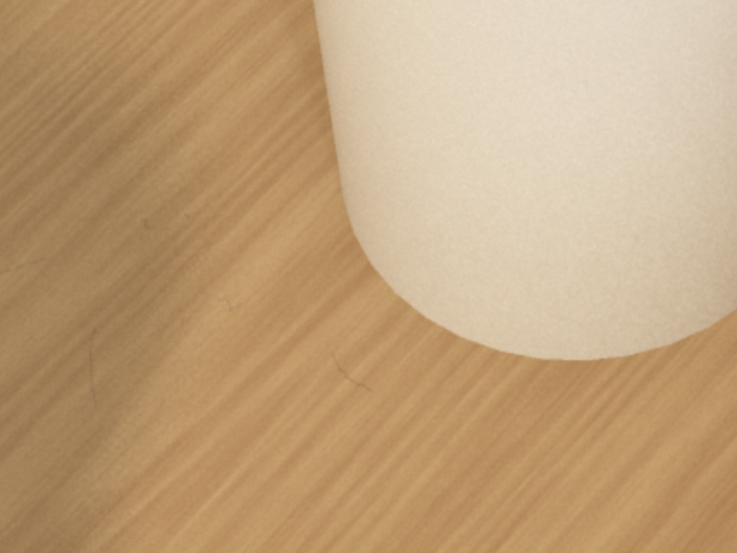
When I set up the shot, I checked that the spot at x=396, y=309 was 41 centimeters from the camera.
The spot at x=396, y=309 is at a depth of 41 centimeters.
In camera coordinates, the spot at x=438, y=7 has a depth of 35.3 centimeters.
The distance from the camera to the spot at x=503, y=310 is 39.8 centimeters.
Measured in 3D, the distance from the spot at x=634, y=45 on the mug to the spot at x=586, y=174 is 2.2 centimeters.
